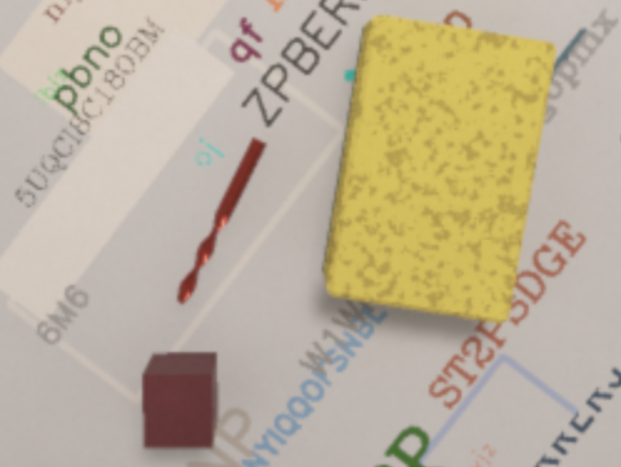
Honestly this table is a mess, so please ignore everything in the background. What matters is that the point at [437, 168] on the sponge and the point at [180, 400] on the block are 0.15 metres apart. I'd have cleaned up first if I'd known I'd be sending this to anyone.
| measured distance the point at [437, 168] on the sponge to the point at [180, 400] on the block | 0.15 metres |
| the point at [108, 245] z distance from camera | 0.428 metres |
